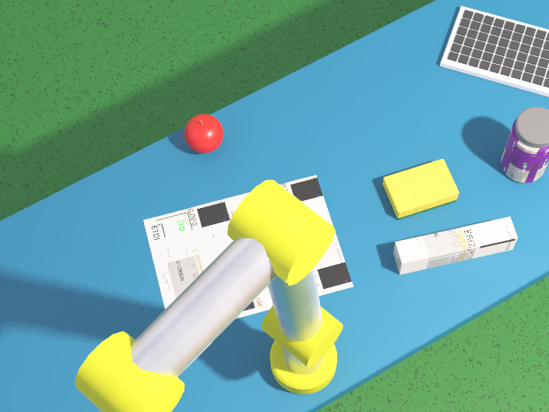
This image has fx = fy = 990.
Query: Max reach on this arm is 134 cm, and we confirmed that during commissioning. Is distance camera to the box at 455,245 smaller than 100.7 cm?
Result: nope
